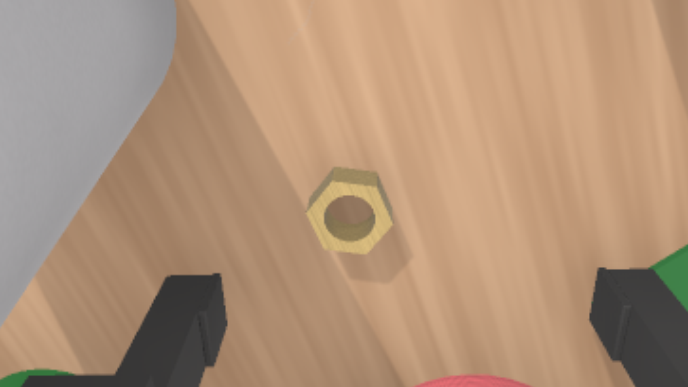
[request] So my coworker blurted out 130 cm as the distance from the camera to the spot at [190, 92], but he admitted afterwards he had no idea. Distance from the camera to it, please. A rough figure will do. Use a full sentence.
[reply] Measured from the camera, the spot at [190, 92] is 14 cm away.
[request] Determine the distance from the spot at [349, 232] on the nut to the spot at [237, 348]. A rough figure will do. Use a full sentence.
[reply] Measured point to point, the spot at [349, 232] on the nut and the spot at [237, 348] are 5 cm apart.
